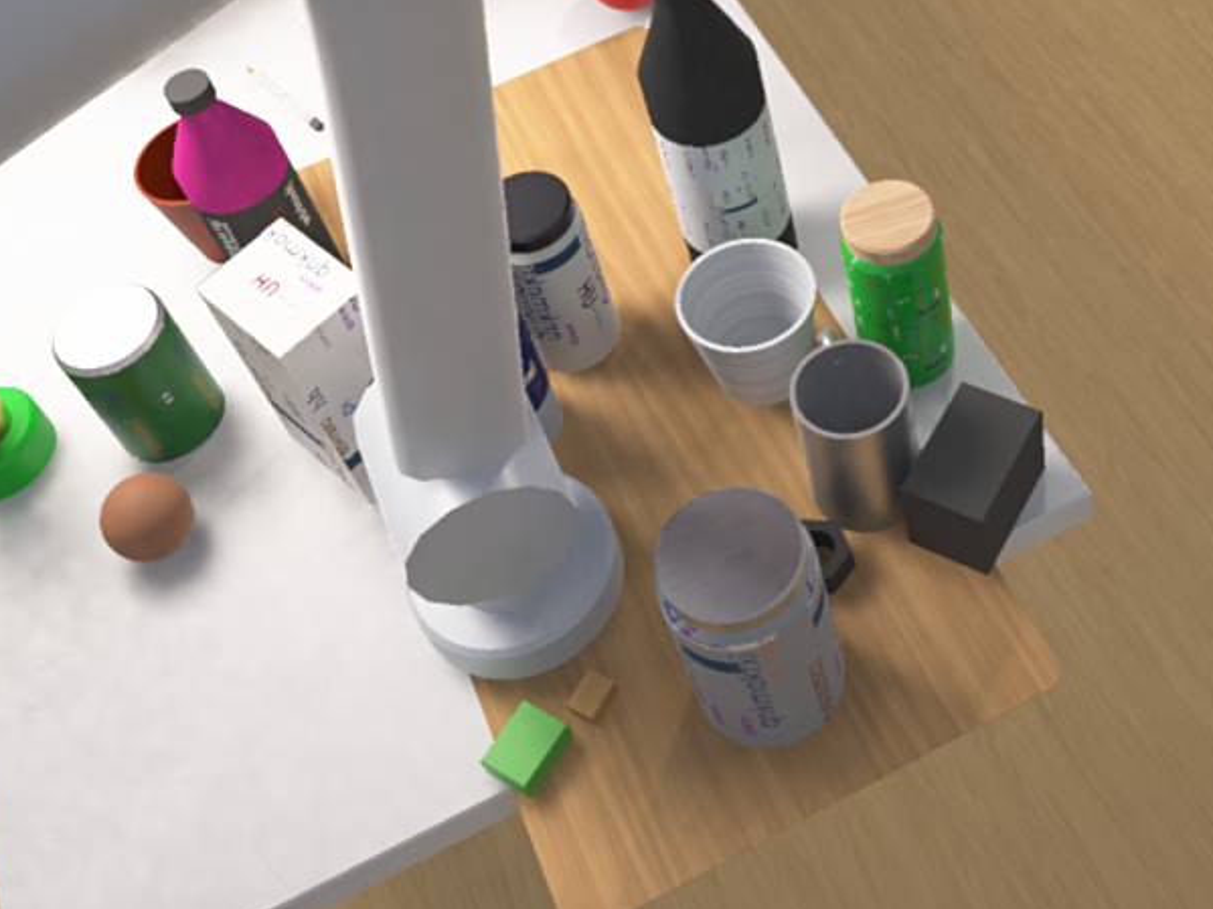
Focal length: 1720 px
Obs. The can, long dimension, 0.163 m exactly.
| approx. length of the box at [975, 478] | 0.132 m |
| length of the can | 0.163 m |
